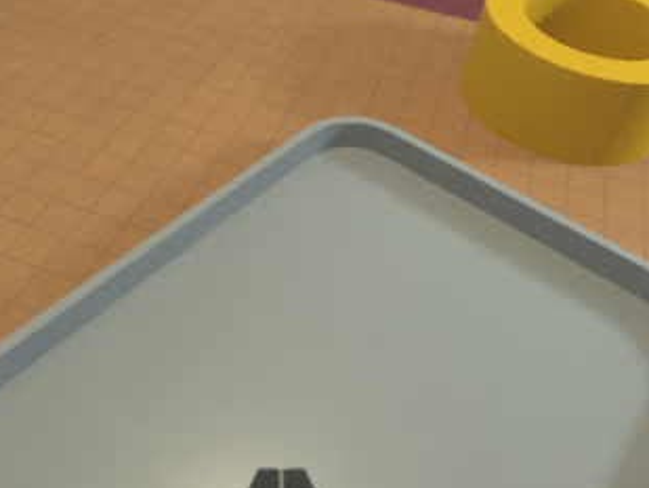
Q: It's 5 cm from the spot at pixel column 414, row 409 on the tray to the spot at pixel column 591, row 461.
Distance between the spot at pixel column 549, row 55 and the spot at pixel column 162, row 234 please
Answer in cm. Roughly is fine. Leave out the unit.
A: 16
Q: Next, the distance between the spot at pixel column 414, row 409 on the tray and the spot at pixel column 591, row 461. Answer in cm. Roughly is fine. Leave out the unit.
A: 5
